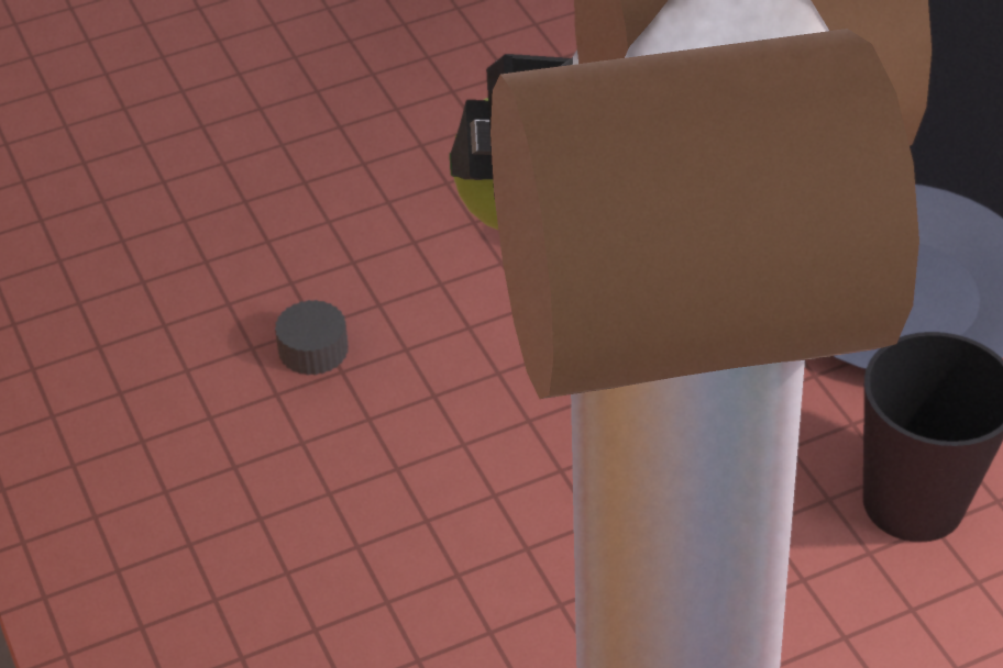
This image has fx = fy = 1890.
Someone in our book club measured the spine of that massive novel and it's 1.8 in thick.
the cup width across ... 3.1 in
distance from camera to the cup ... 44 in
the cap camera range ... 47.5 in
